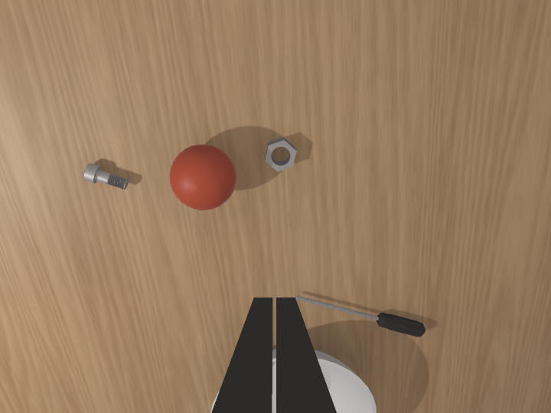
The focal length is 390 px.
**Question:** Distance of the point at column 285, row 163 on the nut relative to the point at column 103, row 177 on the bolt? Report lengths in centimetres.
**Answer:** 12.4 cm or so.

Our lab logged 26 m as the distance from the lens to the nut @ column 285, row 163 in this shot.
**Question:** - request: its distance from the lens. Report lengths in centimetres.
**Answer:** It looks closer to 26.4 cm, so I'd double-check that 26 m.

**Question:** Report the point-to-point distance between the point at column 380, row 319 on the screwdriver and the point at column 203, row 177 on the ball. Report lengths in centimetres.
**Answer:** Around 18.7 cm, point to point.

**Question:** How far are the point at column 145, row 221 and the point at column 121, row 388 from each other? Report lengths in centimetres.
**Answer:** The distance is about 17.1 cm.

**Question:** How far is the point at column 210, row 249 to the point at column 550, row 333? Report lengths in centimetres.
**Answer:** The distance is about 30 cm.

